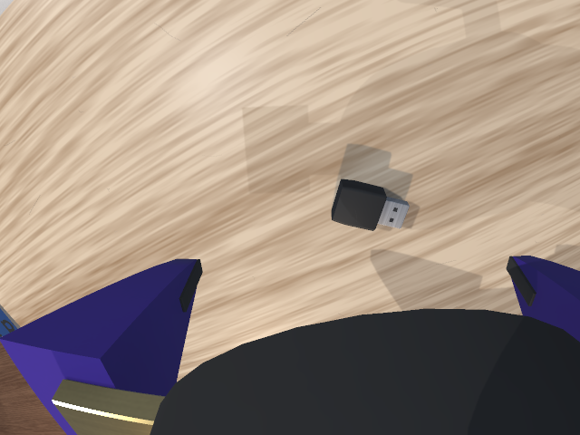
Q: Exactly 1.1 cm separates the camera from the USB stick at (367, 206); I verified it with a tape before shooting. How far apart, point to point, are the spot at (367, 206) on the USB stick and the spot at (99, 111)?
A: 12.6 cm
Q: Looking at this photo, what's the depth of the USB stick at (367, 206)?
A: It looks closer to 16 cm, so I'd double-check that 1.1 cm.
